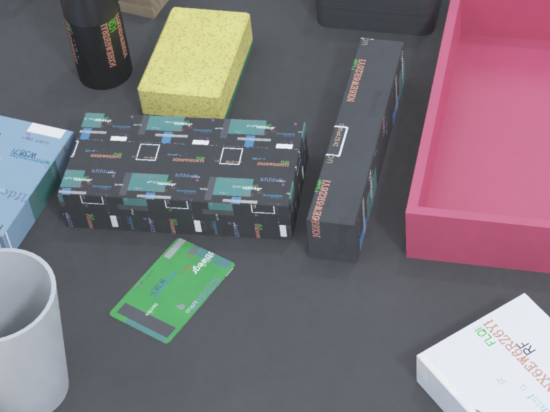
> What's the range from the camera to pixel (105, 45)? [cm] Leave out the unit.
112.7
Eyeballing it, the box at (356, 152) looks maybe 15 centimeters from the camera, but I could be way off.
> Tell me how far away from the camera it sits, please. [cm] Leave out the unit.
102.2
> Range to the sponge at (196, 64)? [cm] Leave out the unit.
111.8
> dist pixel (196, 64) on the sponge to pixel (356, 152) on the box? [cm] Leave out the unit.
17.5
